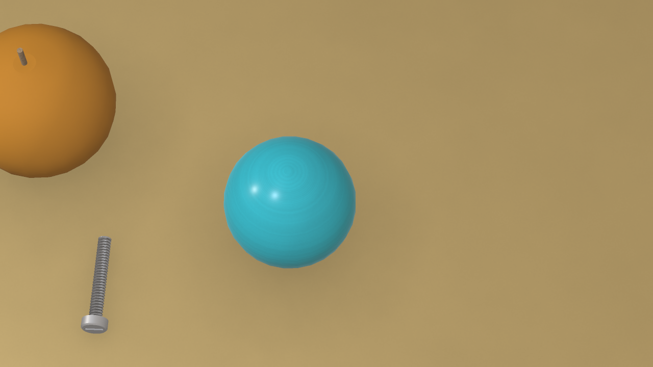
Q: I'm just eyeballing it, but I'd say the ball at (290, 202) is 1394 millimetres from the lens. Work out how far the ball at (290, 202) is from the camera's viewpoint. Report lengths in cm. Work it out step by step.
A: True size: about 5.5 cm
Endpoints: (224, 202), (355, 202)
Size in pixels = 355 - 224 = 131 px
Focal length: about 1510 px
Depth = focal length * true size / size in pixels = 1510 * 5.5 / 131 = 63.4 cm
